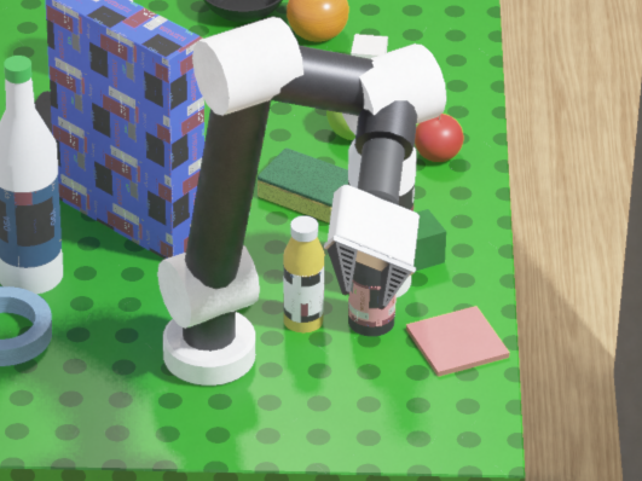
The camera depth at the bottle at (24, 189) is 3.53 m.
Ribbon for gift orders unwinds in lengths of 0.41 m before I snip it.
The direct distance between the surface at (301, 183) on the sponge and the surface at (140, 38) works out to 0.33 m.
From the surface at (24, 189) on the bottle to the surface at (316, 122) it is 0.5 m.
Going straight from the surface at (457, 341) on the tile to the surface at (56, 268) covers 0.47 m.
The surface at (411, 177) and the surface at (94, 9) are 0.41 m apart.
